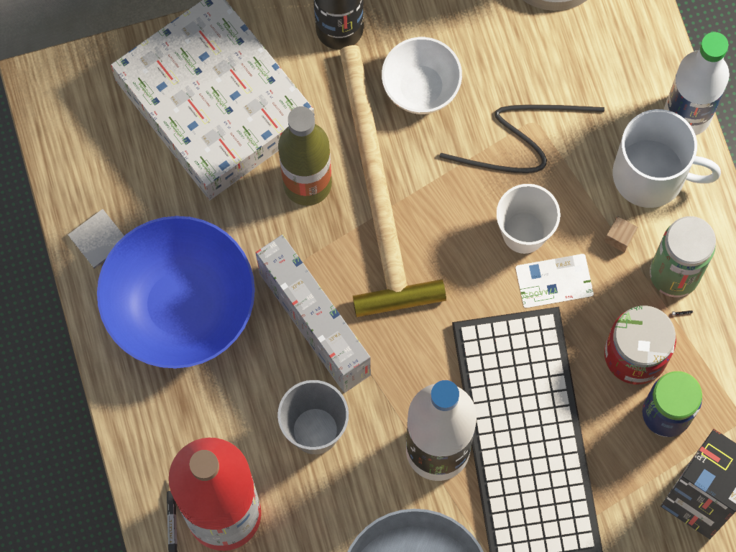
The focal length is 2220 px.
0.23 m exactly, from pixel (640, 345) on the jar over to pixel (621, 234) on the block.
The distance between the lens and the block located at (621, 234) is 3.66 m.
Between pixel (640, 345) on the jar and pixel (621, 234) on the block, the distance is 0.23 m.
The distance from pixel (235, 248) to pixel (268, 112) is 0.24 m.
